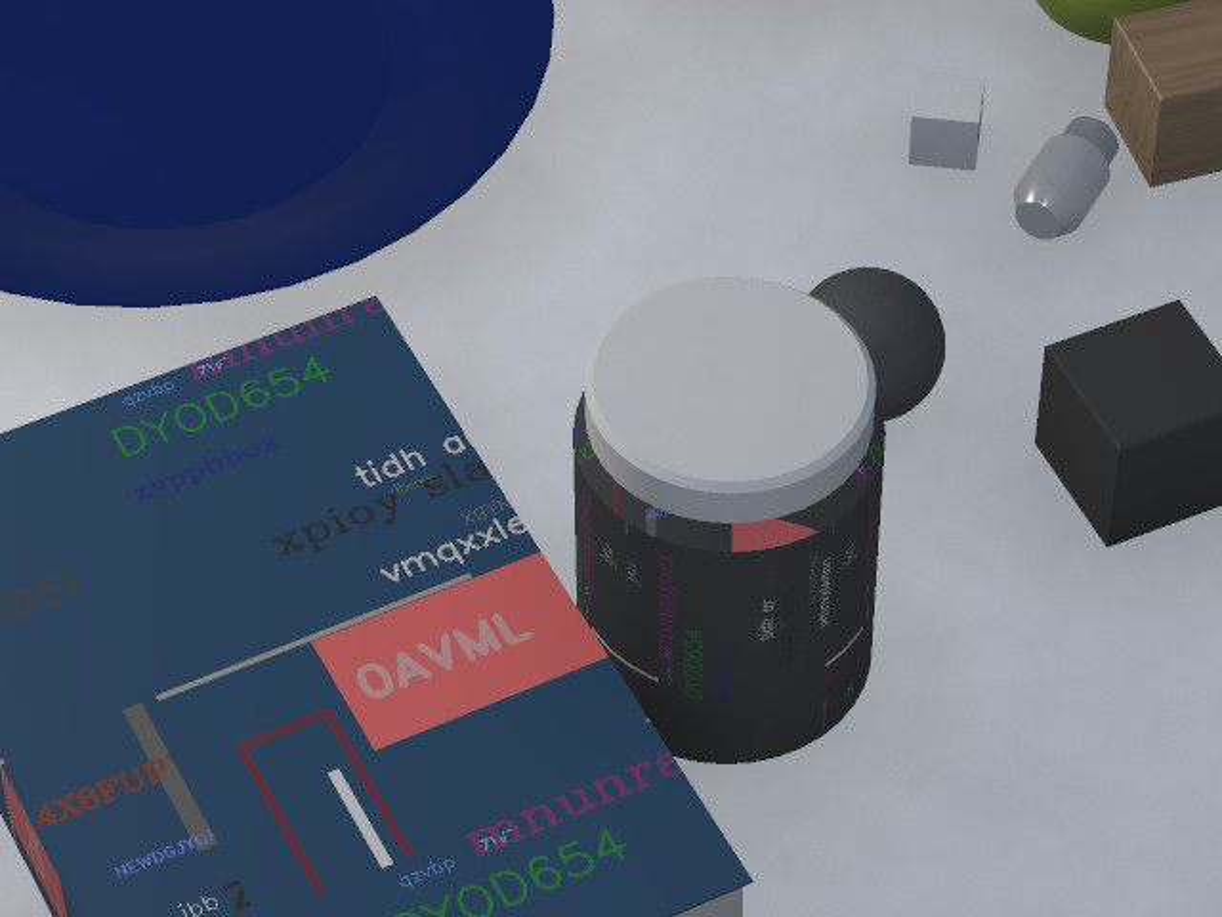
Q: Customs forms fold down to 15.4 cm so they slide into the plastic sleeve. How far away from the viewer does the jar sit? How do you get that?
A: True size ~ 7.5 cm
Endpoints: (575, 520), (879, 520)
Size in pixels = 879 - 575 = 304 px
Focal length ~ 4170 px
Distance from the camera = focal length * true size / size in pixels = 4170 * 7.5 / 304 = 102.9 cm
